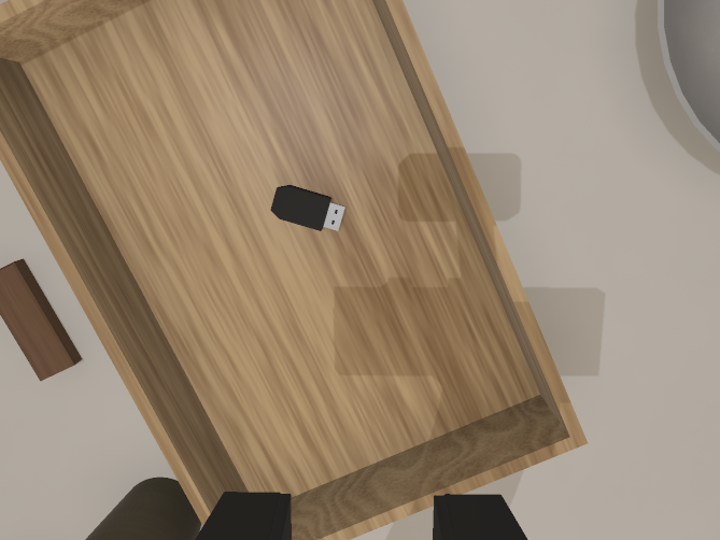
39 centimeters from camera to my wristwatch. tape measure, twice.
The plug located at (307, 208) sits 34.8 centimeters from the camera.
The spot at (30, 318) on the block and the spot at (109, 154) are 10.5 centimeters apart.
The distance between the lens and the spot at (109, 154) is 35.3 centimeters.
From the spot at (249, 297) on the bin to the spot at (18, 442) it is 17.3 centimeters.
